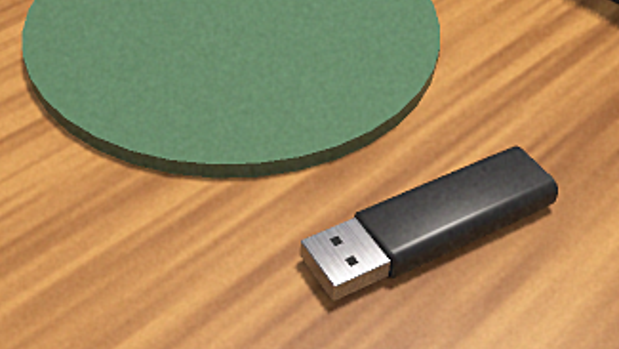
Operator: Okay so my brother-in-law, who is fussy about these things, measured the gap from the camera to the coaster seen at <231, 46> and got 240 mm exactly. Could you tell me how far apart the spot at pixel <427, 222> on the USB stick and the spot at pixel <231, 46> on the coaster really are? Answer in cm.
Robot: 8.1 centimetres.
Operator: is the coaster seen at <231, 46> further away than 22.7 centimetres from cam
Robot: Yes.
